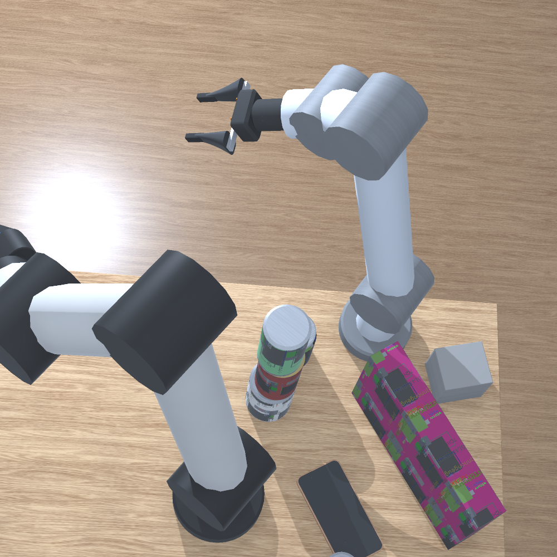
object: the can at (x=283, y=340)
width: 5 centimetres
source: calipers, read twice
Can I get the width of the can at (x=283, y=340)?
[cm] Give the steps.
Real size ~ 5.0 cm (as stated)
Answer: 5.0 cm
